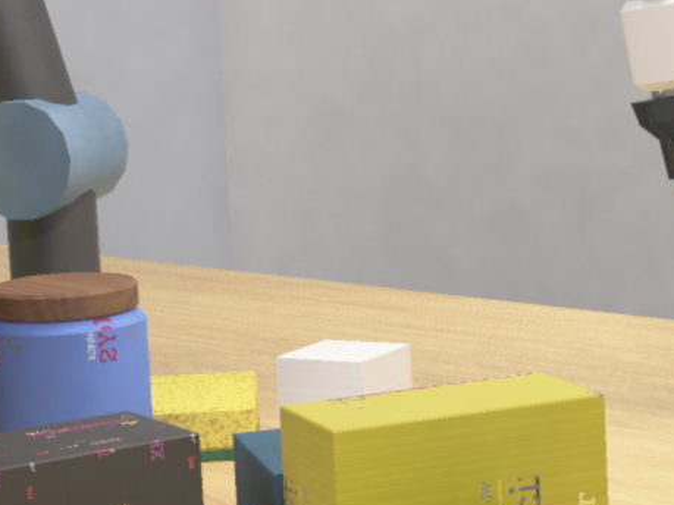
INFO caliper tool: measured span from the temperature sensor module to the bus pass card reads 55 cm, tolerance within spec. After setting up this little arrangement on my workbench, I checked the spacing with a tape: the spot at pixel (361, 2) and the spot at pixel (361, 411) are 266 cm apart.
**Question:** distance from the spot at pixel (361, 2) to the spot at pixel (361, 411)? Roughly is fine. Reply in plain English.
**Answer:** The 3D distance between the spot at pixel (361, 2) and the spot at pixel (361, 411) comes to 266 cm.

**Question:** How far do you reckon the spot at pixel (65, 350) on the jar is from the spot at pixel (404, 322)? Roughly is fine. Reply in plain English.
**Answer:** The spot at pixel (65, 350) on the jar and the spot at pixel (404, 322) are 42 cm apart.

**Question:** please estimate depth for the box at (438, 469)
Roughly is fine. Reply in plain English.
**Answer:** Along the camera's viewing axis, the box at (438, 469) is 80 cm out.

